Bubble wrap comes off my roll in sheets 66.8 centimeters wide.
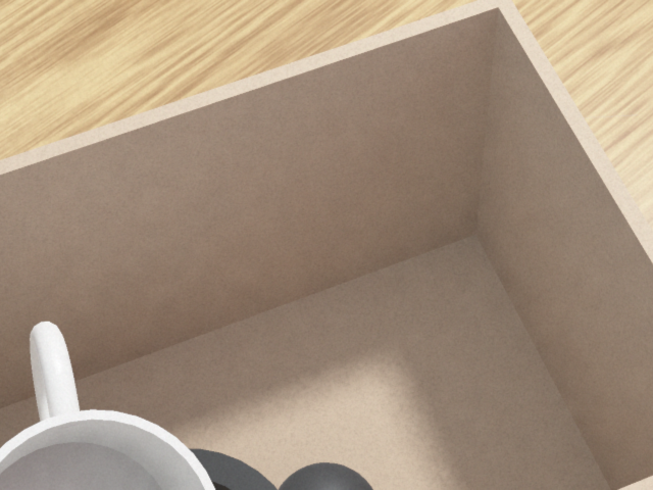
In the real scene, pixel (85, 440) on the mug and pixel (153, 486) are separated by 3.4 centimeters, point to point.
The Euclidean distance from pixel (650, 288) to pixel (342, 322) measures 20.2 centimeters.
